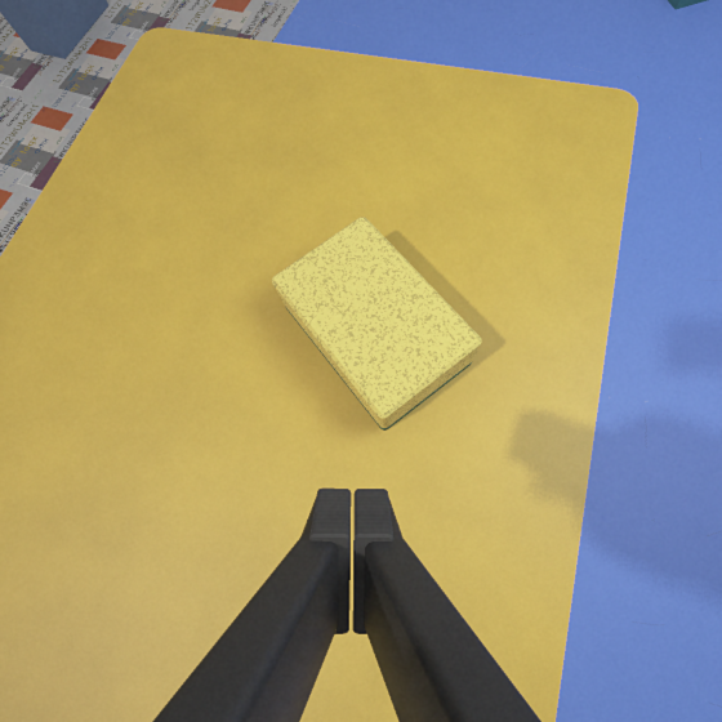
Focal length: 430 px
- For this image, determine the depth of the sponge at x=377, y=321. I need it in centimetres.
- 24.1 centimetres
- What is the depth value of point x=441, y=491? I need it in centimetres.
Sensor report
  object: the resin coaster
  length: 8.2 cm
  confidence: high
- 24.4 centimetres
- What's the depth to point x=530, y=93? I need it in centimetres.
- 33.5 centimetres
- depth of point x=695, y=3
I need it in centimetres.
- 35.3 centimetres
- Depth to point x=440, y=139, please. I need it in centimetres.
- 32.8 centimetres
